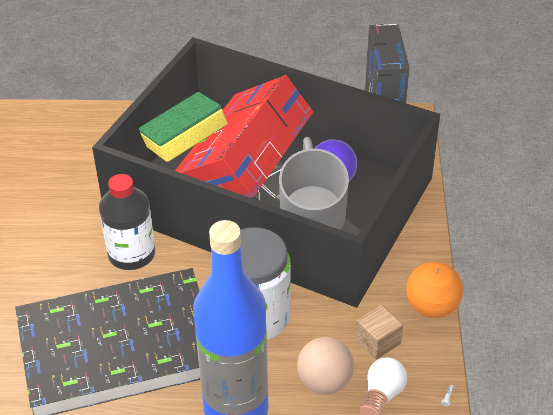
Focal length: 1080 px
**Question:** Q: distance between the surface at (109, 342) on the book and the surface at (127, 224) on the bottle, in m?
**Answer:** Roughly 0.15m

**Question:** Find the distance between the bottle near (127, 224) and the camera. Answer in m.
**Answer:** Roughly 1.35m

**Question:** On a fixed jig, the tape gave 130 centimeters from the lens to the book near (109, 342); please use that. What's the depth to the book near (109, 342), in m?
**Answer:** 1.3m

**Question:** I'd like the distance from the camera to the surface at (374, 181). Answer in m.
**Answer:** Roughly 1.52m

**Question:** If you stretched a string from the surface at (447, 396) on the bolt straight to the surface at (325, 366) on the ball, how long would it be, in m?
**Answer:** Roughly 0.15m

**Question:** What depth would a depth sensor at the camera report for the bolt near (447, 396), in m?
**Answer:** Roughly 1.26m

